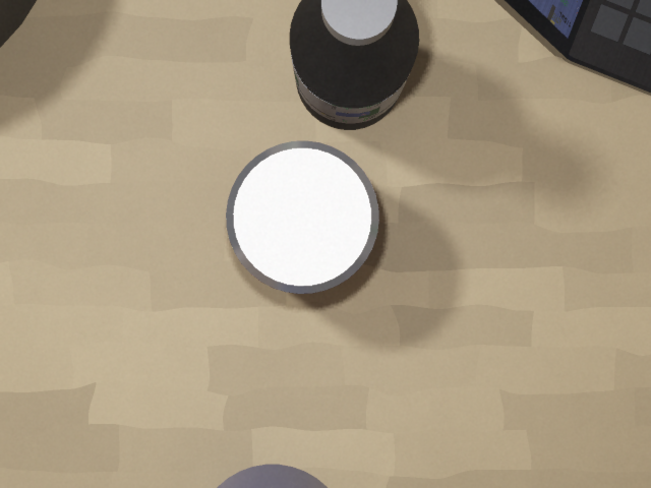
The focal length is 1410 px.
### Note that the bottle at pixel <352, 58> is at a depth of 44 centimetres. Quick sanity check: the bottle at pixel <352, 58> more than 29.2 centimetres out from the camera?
yes

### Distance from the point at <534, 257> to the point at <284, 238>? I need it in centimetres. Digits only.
12.8

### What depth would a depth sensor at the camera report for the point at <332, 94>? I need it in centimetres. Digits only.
46.8

